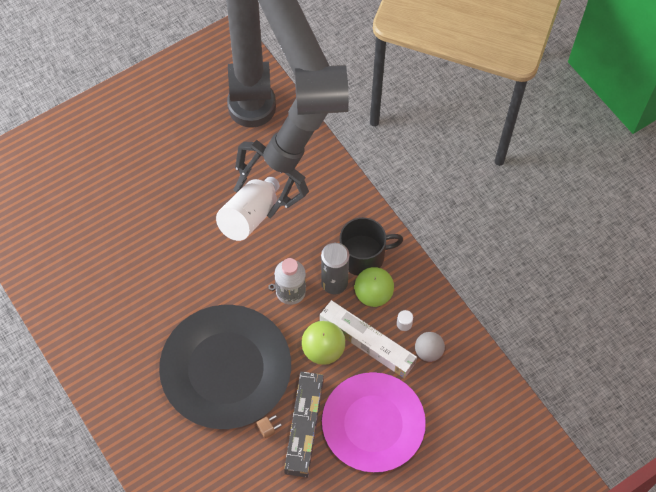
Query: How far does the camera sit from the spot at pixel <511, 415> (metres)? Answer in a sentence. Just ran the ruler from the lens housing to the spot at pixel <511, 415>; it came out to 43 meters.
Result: About 2.24 meters, going by the photo. Is 43 meters a typo?
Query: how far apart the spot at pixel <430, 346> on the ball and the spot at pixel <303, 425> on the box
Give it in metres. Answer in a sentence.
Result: My estimate is 0.28 meters.
